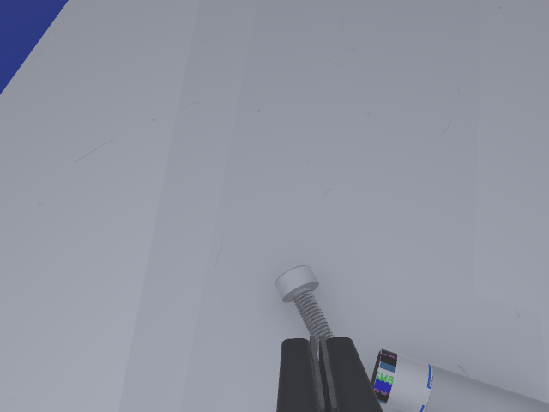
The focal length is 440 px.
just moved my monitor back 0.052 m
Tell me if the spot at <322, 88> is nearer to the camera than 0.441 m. yes
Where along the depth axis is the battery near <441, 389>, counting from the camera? 0.171 m
